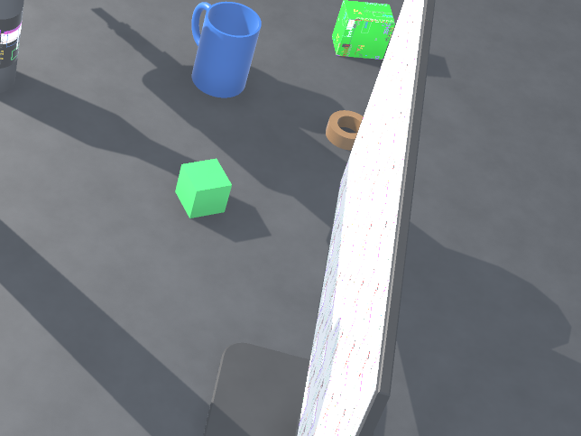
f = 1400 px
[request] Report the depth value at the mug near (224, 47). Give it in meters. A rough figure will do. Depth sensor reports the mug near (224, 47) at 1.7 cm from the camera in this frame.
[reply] About 1.7 m, going by the photo. Is 1.7 cm a typo?
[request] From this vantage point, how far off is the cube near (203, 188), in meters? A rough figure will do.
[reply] 1.6 m
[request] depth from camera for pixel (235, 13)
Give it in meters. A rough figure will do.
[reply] 1.8 m
